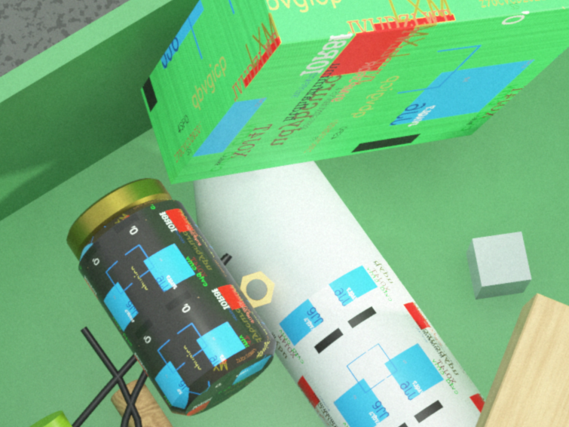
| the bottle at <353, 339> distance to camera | 0.95 metres |
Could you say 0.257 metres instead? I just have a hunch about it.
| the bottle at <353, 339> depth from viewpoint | 0.95 metres |
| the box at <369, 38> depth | 0.836 metres |
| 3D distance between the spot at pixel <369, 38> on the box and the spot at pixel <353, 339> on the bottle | 0.199 metres |
